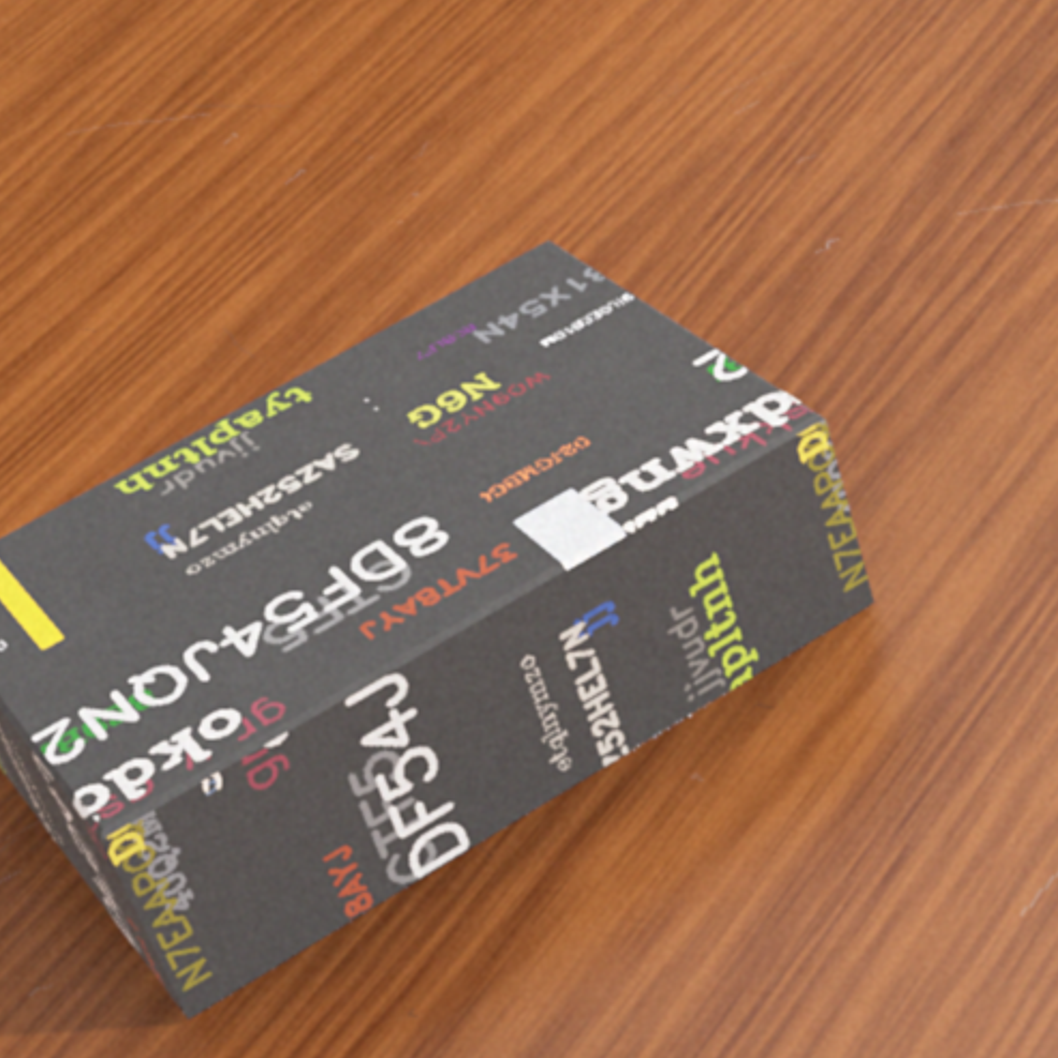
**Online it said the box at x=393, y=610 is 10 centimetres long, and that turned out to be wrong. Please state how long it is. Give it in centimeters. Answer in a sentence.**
The span of the box at x=393, y=610 along its longest direction is 11 cm.

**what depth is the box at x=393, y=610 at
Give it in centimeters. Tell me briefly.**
The scene depth at the box at x=393, y=610 is 35.9 cm.

